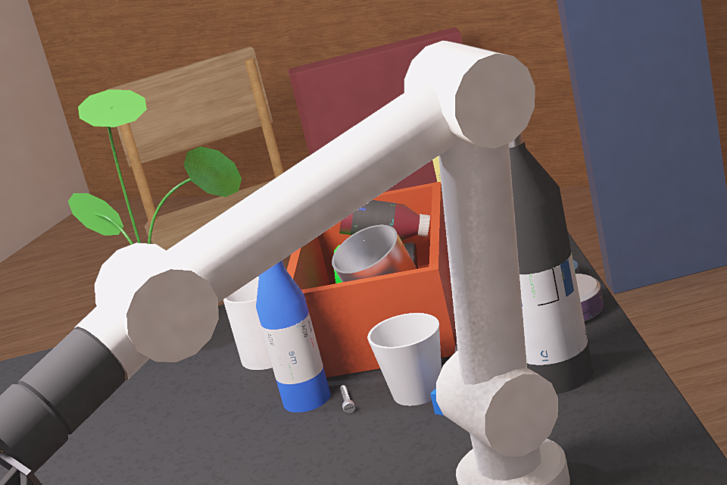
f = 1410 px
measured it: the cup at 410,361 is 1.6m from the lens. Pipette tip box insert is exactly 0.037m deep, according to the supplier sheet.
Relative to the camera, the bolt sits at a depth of 1.6m.
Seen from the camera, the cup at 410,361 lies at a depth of 1.6m.
